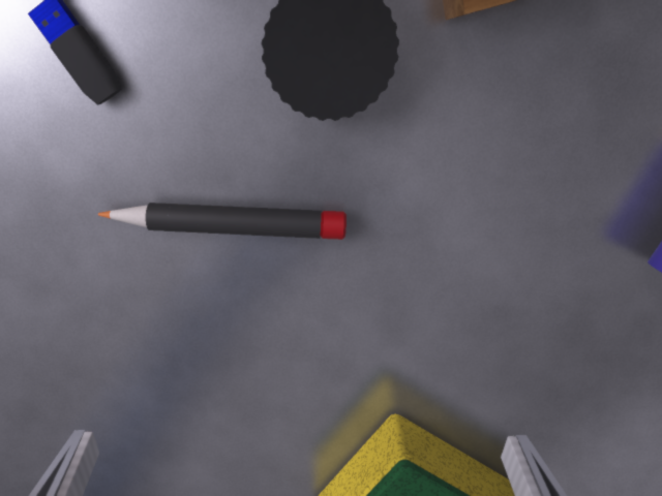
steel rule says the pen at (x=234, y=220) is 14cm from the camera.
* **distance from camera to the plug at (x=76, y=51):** 12.6cm.
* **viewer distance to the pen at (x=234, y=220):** 14cm.
